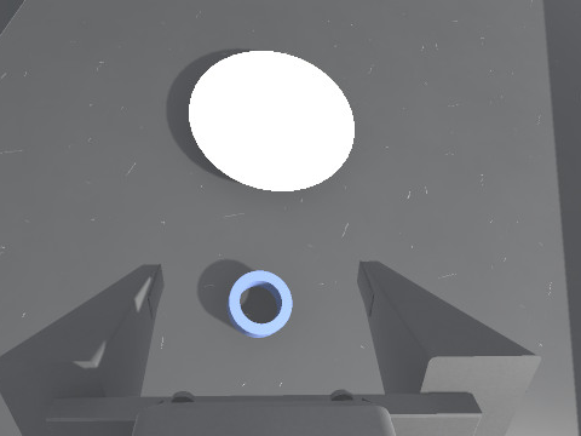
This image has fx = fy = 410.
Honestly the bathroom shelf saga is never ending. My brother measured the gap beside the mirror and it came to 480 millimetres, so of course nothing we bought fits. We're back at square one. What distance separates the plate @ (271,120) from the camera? Approximately 386 millimetres.
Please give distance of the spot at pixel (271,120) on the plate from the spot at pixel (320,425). Approximately 336 millimetres.
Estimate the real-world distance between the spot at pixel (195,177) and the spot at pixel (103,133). Approximately 90 millimetres.
